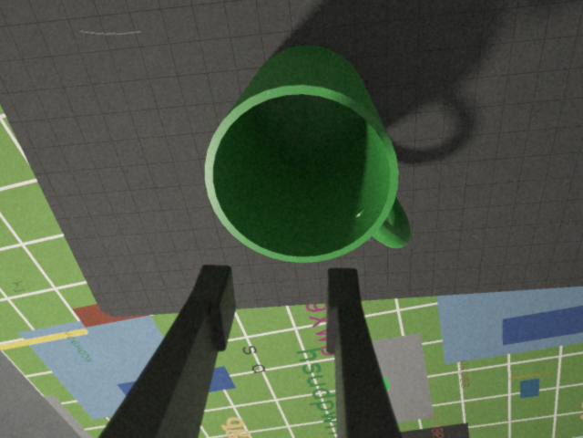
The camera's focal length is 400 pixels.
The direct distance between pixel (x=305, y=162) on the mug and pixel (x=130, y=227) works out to 0.141 metres.
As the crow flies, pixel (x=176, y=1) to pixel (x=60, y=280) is 0.235 metres.
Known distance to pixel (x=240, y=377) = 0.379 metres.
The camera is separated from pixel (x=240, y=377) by 0.379 metres.
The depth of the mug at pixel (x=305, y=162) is 0.261 metres.
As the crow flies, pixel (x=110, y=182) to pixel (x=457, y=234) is 0.25 metres.
